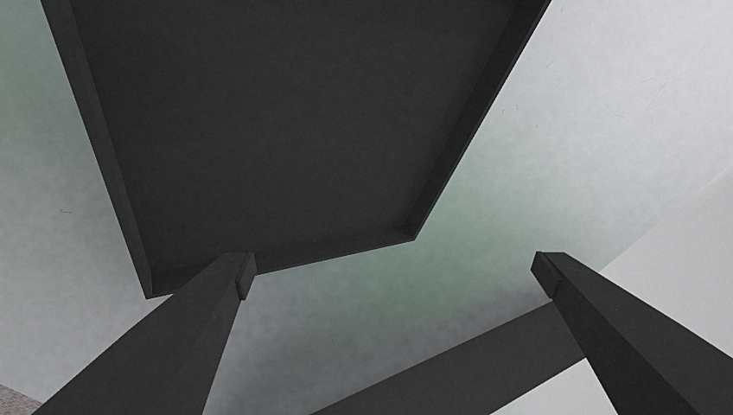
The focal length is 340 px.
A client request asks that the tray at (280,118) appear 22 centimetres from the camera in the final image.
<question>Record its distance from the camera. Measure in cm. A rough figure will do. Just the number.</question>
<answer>20</answer>
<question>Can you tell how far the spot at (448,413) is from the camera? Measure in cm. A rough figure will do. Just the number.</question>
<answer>90</answer>
